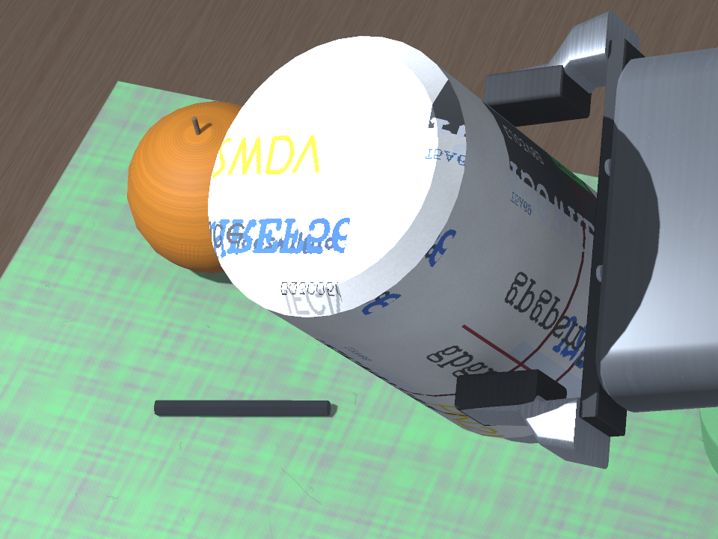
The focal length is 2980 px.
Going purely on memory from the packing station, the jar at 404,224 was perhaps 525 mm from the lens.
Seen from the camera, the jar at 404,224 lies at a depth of 851 mm.
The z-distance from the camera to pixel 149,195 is 1387 mm.
